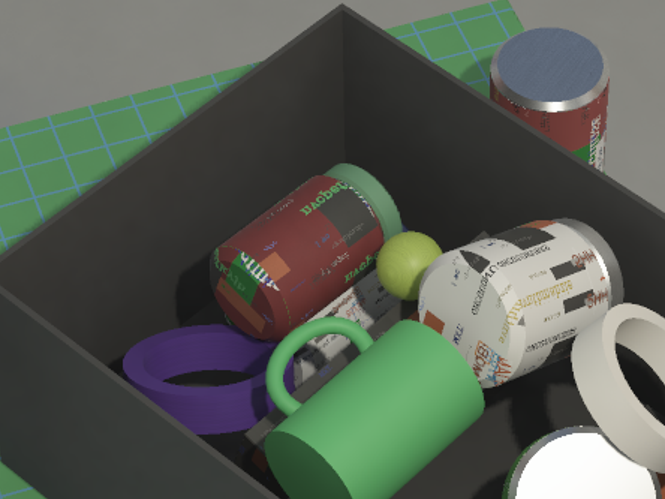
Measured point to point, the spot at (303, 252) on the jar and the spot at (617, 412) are 0.2m apart.
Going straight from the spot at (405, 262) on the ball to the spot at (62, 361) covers 0.2m.
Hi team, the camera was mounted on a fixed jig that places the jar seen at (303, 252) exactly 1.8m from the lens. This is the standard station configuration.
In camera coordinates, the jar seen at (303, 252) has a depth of 1.8m.
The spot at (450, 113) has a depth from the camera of 1.9m.
